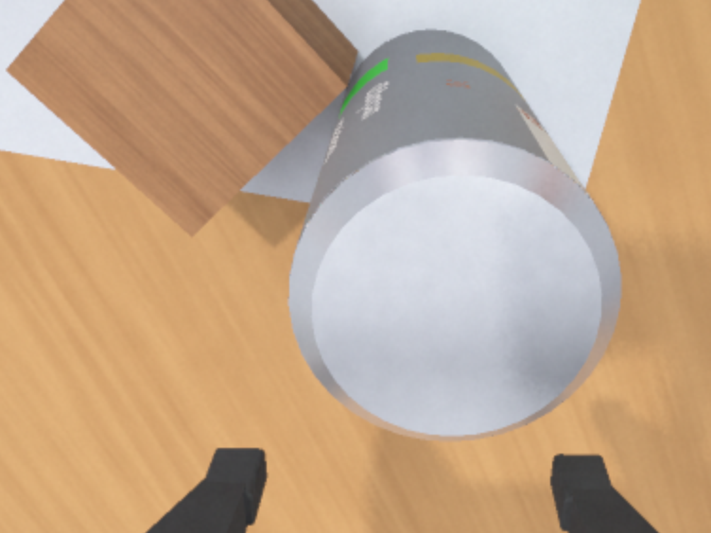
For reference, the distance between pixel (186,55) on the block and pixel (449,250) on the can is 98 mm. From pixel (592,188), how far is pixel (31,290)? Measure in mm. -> 188 mm.
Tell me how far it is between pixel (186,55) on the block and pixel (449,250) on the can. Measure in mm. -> 98 mm.
